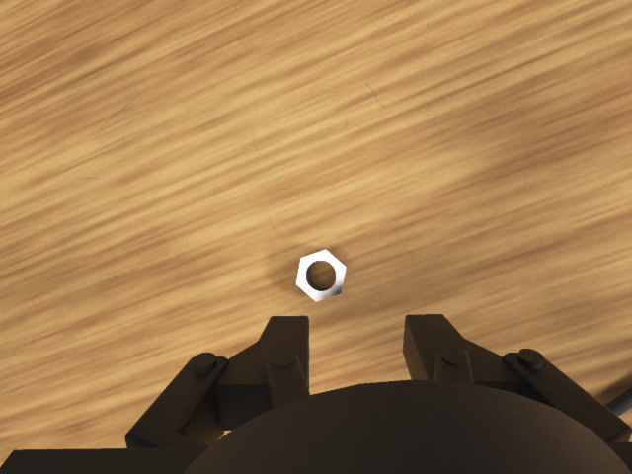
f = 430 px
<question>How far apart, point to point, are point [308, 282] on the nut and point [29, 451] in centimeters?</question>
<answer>9.8 cm</answer>
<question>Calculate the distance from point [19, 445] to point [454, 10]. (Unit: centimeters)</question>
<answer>24 cm</answer>
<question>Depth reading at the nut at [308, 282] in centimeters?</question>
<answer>15 cm</answer>
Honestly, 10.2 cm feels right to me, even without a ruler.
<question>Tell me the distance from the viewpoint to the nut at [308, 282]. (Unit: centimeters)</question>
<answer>15 cm</answer>
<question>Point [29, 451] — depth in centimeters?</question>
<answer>6 cm</answer>
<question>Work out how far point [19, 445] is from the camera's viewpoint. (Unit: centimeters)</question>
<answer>17.7 cm</answer>
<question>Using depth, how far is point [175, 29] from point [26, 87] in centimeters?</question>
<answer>6.8 cm</answer>
